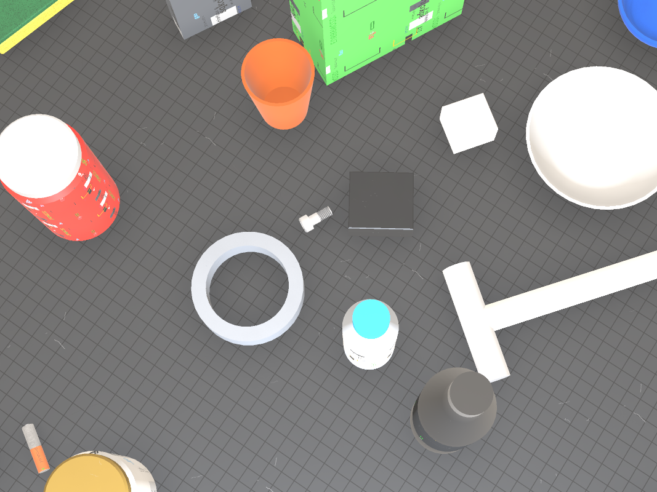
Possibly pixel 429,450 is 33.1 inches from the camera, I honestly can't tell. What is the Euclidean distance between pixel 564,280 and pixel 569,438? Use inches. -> 5.7 inches.
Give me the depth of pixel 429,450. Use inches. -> 35.8 inches.
